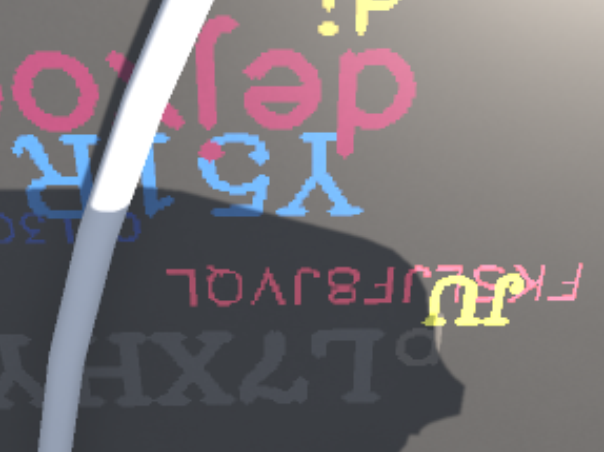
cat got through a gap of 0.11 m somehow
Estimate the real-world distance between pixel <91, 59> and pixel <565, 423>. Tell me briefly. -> About 0.09 m apart.
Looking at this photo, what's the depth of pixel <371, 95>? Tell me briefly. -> Approximately 0.119 m.
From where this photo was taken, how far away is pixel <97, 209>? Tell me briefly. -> Somewhere near 0.121 m.
